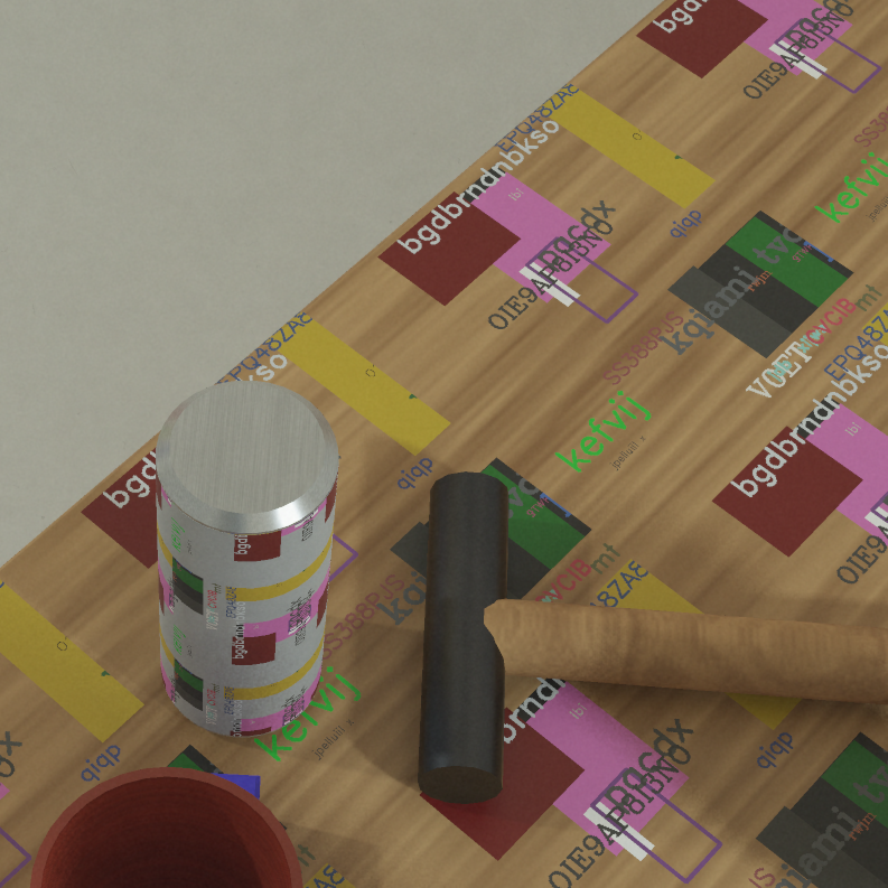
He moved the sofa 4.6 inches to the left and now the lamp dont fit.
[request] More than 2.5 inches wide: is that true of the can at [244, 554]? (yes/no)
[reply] no
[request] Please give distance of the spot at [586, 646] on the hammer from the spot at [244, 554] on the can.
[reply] approximately 5.9 inches
